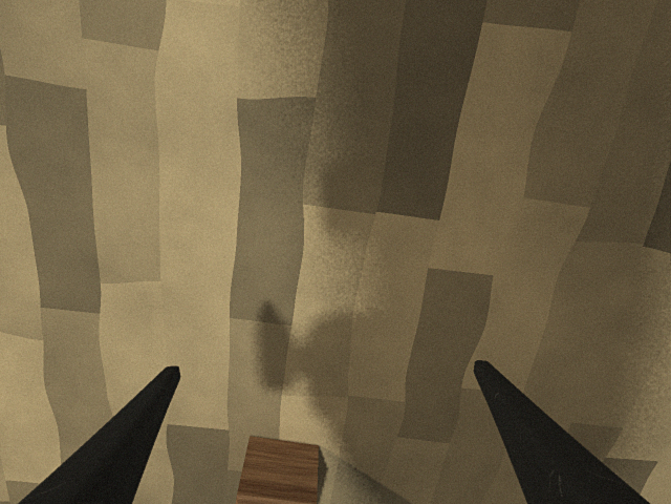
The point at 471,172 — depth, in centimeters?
19.4

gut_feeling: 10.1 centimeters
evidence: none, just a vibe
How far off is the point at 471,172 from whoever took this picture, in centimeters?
19.4

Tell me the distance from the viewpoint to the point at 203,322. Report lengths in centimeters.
22.2

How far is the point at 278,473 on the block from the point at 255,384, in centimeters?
4.6

